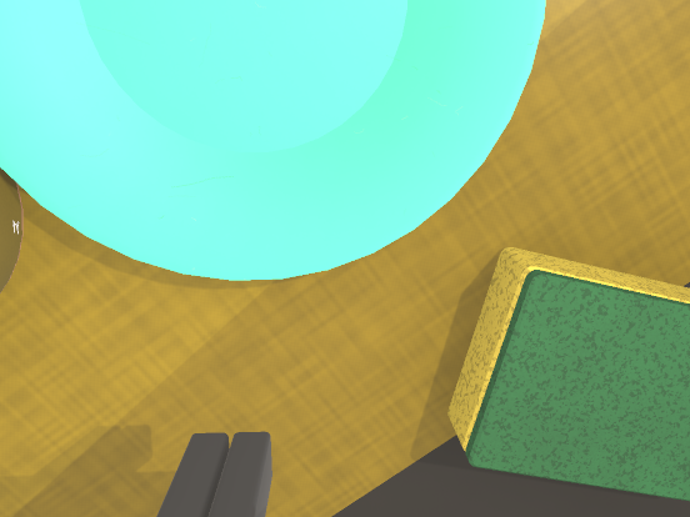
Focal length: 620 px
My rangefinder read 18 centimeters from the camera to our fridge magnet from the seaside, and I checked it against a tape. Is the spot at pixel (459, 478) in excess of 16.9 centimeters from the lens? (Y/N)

Y

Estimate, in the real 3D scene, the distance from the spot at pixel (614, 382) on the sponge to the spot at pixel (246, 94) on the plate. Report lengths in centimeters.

13.8

